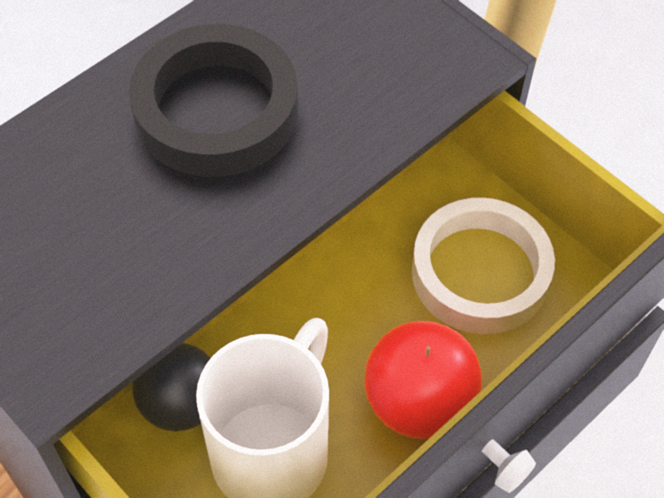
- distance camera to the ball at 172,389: 710 mm
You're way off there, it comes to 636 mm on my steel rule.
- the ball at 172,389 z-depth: 636 mm
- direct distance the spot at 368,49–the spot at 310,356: 206 mm
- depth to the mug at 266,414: 676 mm
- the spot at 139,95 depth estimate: 653 mm
